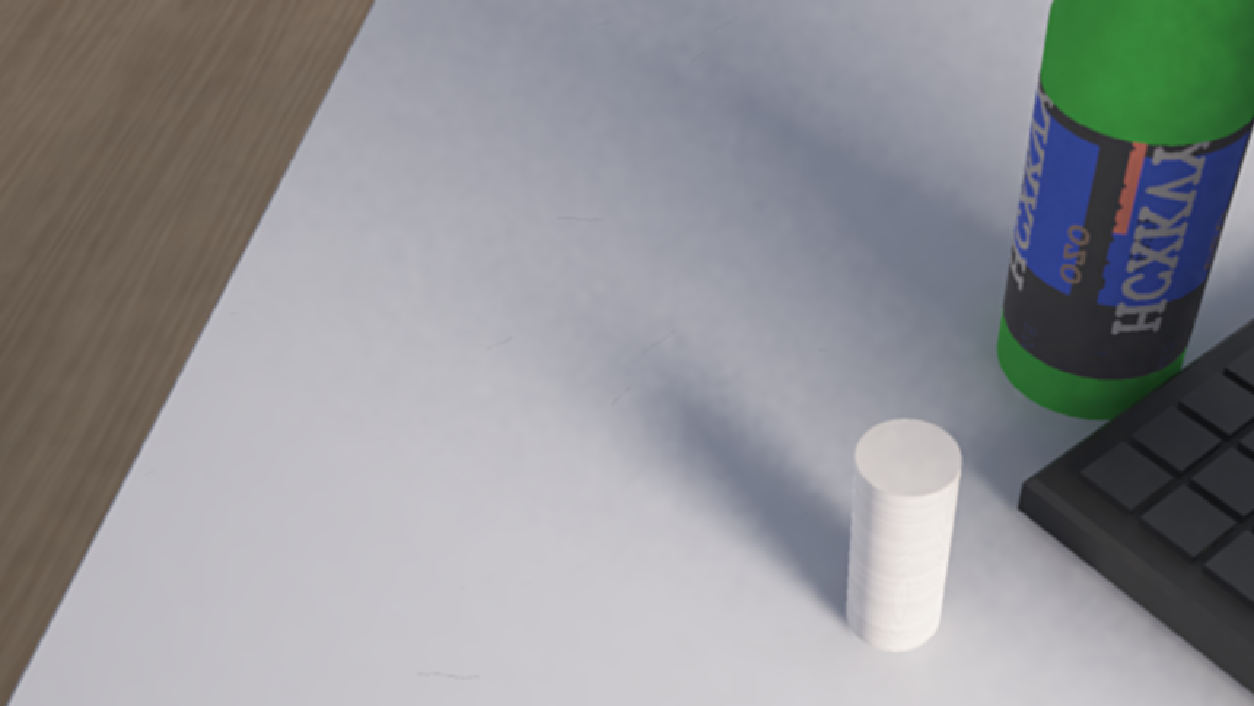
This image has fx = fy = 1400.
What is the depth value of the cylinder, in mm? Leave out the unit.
293
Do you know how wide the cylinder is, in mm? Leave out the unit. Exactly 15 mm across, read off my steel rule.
15
